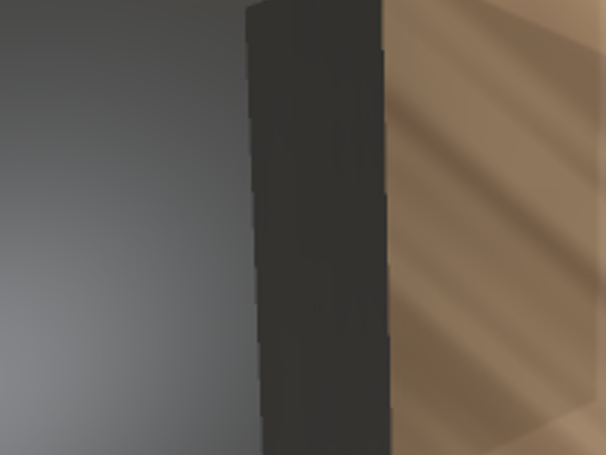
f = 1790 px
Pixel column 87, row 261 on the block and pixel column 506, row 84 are 0.031 m apart.
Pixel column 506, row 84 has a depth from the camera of 0.123 m.
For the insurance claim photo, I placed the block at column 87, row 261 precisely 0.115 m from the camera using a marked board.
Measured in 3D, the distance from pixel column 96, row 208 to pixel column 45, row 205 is 0.004 m.
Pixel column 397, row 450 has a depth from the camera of 0.134 m.
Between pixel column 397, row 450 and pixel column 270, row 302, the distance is 0.026 m.
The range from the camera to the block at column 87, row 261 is 0.115 m.
